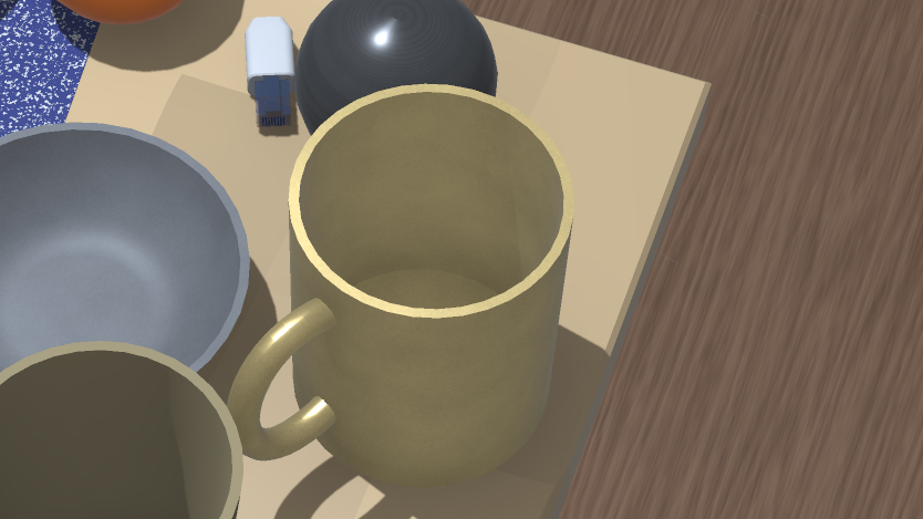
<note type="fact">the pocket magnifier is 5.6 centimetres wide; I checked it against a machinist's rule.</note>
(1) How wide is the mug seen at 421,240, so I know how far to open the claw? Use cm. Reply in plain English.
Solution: For the mug seen at 421,240, the width is 8 centimetres.
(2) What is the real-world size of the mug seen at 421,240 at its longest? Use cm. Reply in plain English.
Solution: The true length of the mug seen at 421,240, not its pixel size, is 12.6 centimetres.
